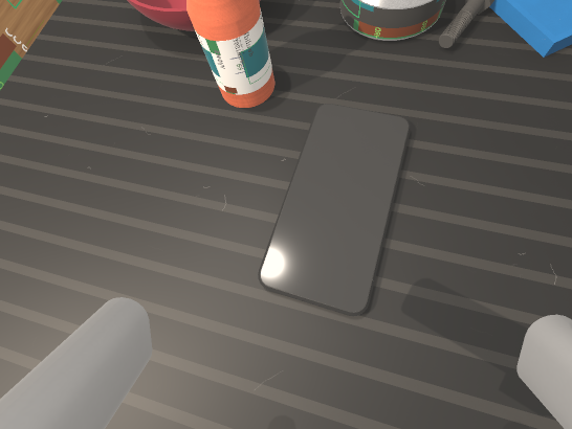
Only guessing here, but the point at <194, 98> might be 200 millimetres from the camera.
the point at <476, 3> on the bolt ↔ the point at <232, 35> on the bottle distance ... 195 millimetres.
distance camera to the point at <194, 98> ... 273 millimetres.
